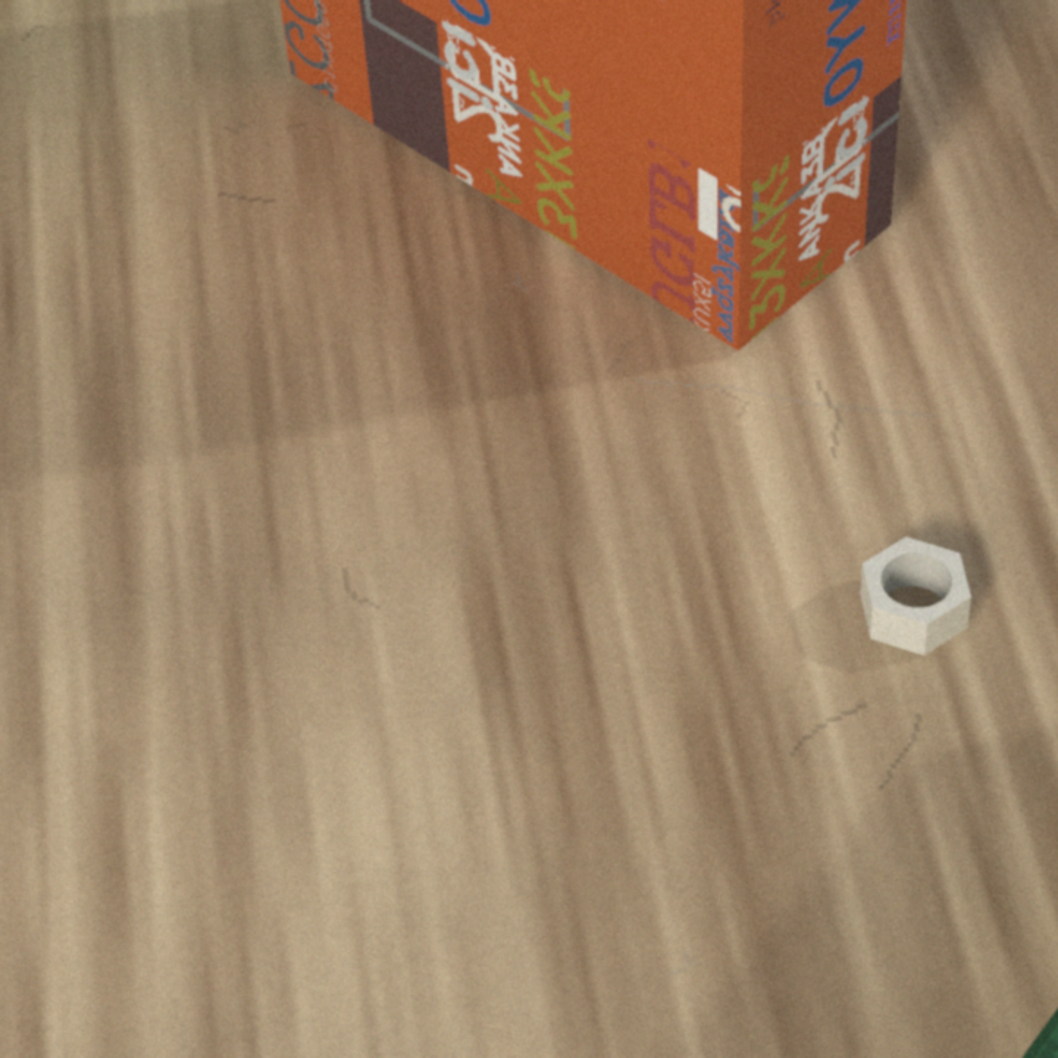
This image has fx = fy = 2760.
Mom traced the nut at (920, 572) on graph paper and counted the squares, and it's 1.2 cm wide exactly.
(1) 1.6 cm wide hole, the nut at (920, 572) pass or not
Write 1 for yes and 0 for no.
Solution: 1
